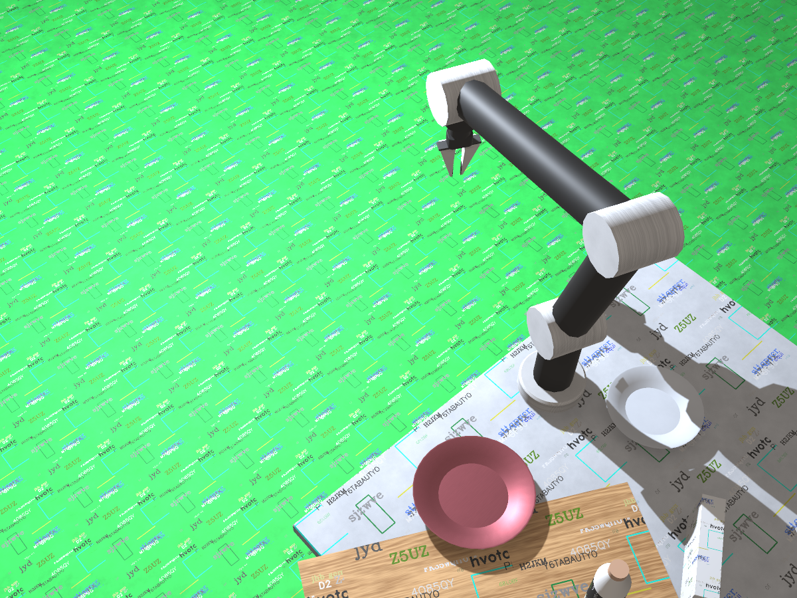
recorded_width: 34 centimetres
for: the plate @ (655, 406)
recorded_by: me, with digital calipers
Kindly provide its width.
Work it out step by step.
Physical size ≈ 34.0 cm (as stated)
No estimate is needed, so the answer is 34.0 cm.
